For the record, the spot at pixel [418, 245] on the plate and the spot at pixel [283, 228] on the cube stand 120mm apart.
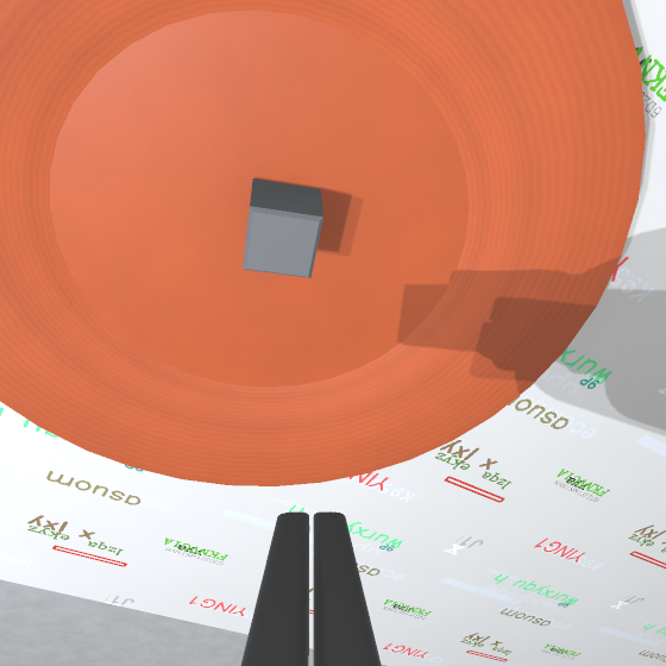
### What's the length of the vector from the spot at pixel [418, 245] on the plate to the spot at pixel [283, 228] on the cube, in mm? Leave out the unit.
120

